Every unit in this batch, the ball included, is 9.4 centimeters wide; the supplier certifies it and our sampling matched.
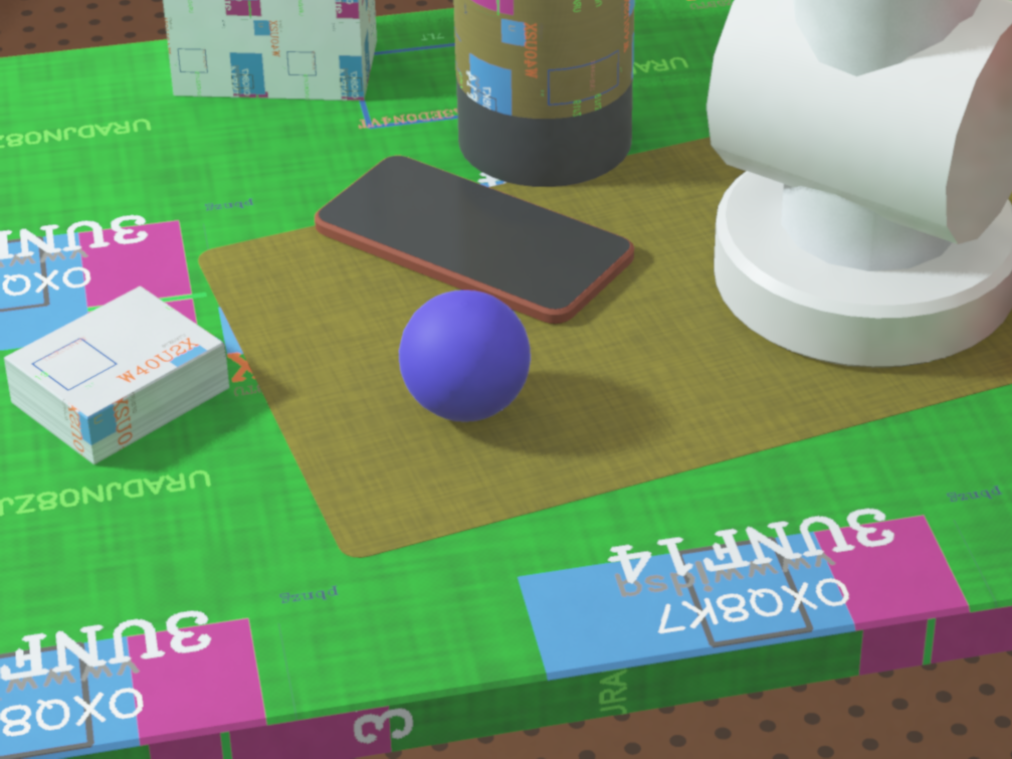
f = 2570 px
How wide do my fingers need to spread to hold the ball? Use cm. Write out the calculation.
Actual span = 9.4 cm, as given
No estimate is needed, so the answer is 9.4 cm.
